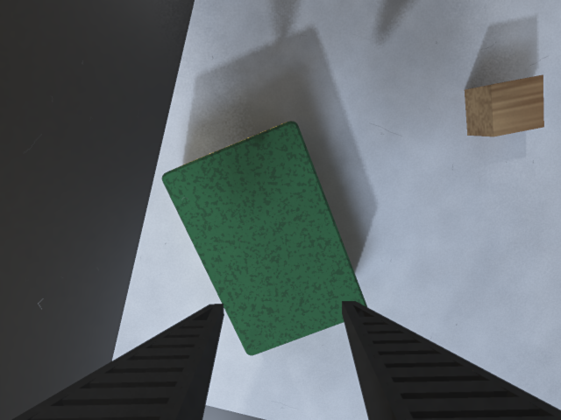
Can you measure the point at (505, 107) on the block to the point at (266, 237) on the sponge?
About 4.6 inches.
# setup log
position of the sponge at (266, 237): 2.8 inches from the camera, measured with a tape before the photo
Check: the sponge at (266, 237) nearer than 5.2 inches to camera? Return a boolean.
True
